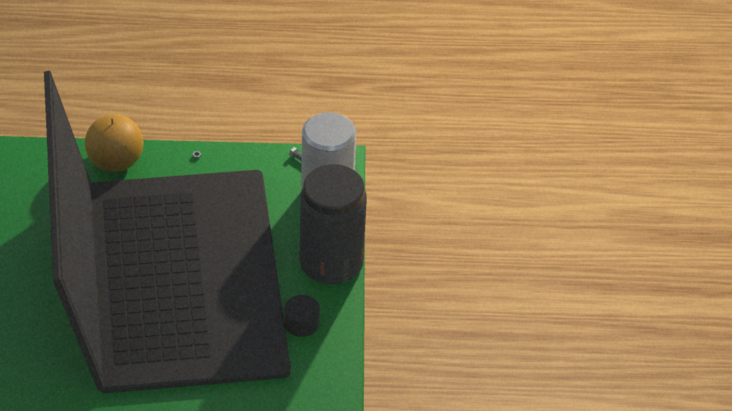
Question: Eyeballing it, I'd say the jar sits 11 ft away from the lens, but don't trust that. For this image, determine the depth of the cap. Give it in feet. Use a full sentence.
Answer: Relative to the camera, the cap sits at a depth of 7.9 ft.

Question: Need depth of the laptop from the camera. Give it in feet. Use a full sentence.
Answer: The camera is separated from the laptop by 8.1 ft.

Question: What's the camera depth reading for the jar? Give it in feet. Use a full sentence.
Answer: Along the camera's viewing axis, the jar is 7.8 ft out.

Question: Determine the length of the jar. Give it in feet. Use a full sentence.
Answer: The longest visible dimension of the jar is 0.5 ft.

